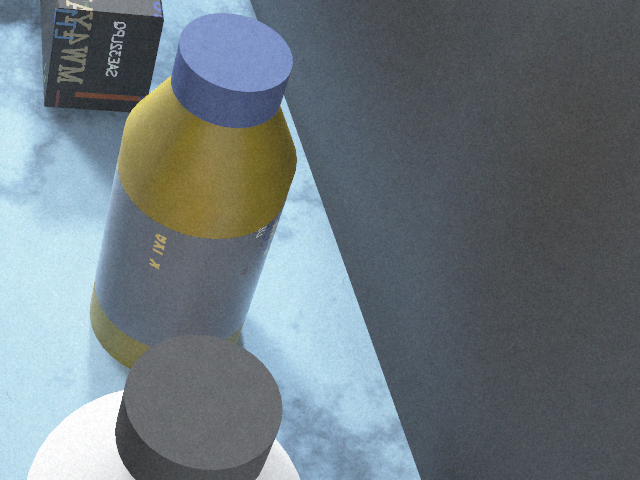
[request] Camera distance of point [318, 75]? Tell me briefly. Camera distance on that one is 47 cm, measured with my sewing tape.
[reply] 47 cm.
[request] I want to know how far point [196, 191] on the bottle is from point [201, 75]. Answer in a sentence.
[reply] It comes to 3.3 cm.
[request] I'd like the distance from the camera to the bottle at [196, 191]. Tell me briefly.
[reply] Depth: 34.5 cm.
